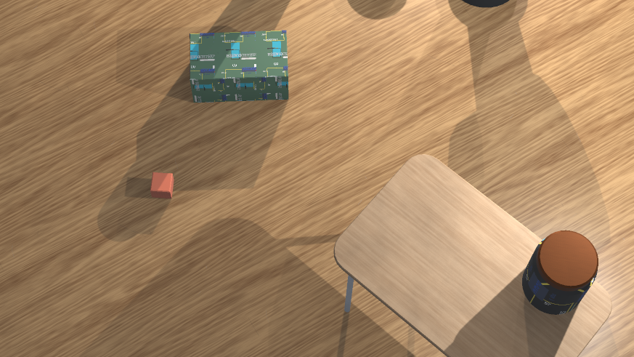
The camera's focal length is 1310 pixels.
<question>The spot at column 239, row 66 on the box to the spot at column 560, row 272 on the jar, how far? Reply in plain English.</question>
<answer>The segment joining the spot at column 239, row 66 on the box and the spot at column 560, row 272 on the jar has a length of 1.8 ft.</answer>
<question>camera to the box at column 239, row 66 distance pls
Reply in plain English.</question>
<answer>In camera coordinates, the box at column 239, row 66 has a depth of 5.8 ft.</answer>
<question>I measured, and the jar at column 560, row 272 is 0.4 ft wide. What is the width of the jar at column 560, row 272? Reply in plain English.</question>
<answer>The width across the jar at column 560, row 272 works out to 0.4 ft.</answer>
